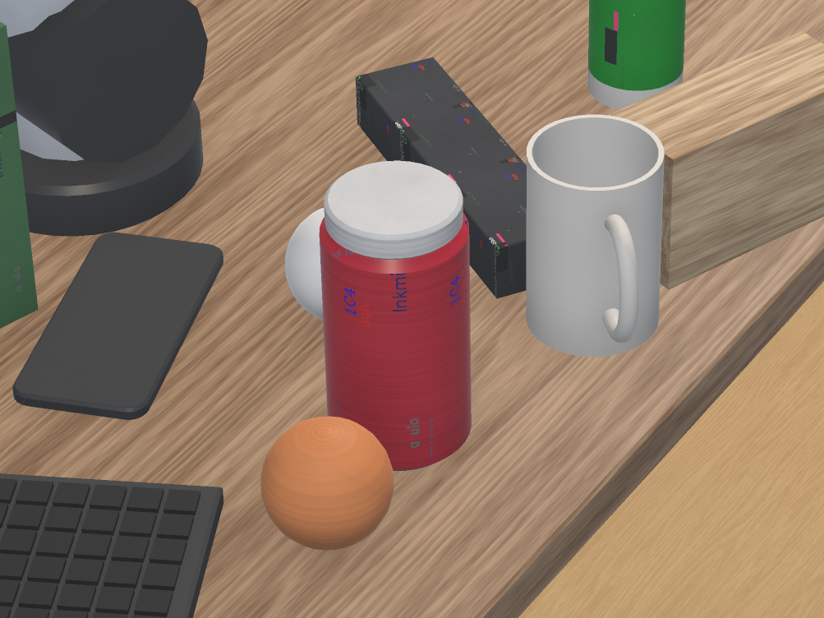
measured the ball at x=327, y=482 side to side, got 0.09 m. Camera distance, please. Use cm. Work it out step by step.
Physical size ≈ 9.0 cm (as stated)
Edges: (260, 483), (393, 483)
Size in pixels = 393 − 260 = 133 px
Focal length ≈ 3080 px
Depth = focal length × physical size / size in pixels = 3080 × 9.0 / 133 = 208.4 cm
